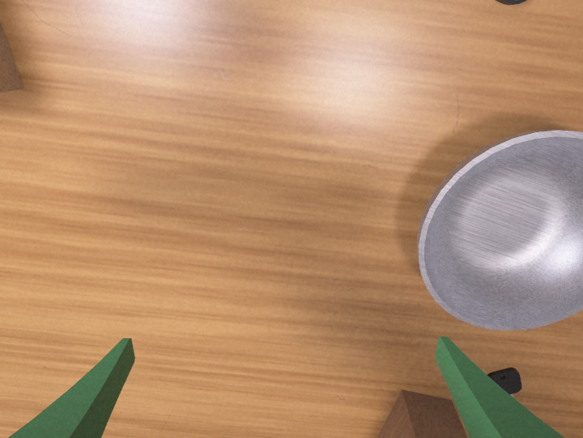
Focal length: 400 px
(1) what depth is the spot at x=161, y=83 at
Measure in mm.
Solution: 214 millimeters
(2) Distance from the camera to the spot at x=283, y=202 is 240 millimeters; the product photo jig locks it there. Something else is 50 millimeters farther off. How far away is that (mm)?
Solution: 290 millimeters
